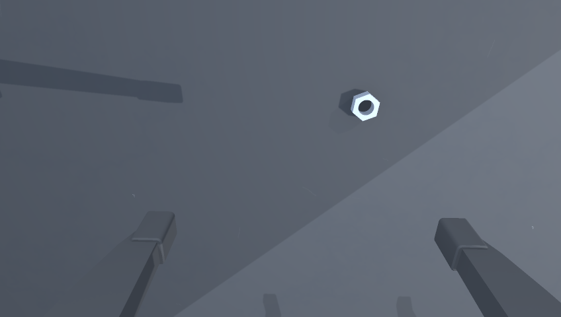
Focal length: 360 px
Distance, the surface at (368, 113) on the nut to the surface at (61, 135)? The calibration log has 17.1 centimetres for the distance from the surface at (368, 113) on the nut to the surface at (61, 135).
17.1 centimetres
